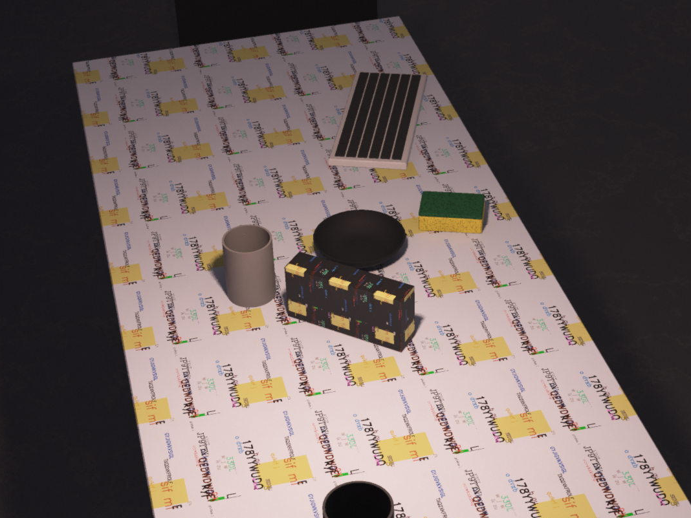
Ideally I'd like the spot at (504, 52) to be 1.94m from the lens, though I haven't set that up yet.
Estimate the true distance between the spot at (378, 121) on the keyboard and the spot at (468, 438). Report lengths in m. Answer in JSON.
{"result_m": 0.78}
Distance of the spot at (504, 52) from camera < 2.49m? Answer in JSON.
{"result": false}
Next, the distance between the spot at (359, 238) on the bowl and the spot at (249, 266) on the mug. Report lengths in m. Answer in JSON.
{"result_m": 0.23}
